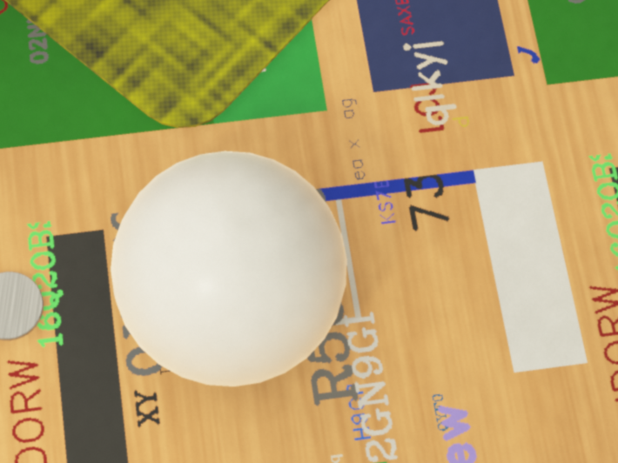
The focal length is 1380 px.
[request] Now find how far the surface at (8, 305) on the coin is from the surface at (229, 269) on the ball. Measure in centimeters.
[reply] 8.1 centimetres.
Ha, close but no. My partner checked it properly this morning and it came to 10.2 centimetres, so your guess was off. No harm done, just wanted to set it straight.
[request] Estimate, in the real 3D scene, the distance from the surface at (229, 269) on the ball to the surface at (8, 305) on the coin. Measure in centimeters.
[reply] 10.2 centimetres.
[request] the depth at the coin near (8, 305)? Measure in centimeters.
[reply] 46.1 centimetres.
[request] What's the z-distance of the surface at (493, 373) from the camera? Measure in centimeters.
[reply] 46.5 centimetres.
